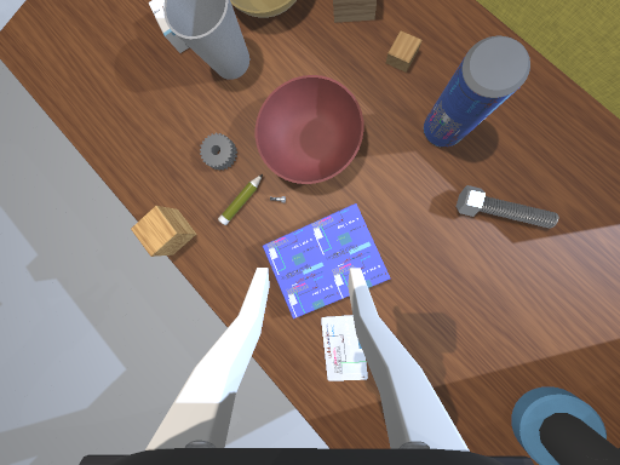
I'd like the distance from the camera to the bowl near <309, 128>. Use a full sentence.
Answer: Seen from the camera, the bowl near <309, 128> lies at a depth of 38.3 cm.
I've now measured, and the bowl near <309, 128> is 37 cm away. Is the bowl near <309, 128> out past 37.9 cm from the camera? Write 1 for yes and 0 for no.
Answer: 0
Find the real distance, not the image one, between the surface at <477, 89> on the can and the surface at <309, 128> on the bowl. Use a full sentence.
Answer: A string stretched from the surface at <477, 89> on the can to the surface at <309, 128> on the bowl would measure 20.2 cm.
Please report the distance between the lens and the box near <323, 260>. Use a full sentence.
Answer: The box near <323, 260> is at a depth of 34 cm.
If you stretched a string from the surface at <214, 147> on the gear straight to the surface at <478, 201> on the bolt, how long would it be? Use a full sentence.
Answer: The segment joining the surface at <214, 147> on the gear and the surface at <478, 201> on the bolt has a length of 34.1 cm.
